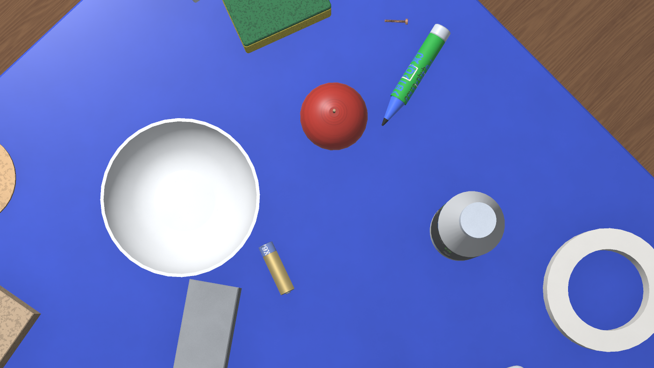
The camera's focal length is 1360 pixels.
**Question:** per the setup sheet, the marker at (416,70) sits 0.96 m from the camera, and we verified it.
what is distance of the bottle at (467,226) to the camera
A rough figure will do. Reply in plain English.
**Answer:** Depth: 0.84 m.

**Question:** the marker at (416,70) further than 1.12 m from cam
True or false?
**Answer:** false

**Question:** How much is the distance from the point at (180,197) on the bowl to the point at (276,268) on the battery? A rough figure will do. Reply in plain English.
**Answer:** 0.09 m

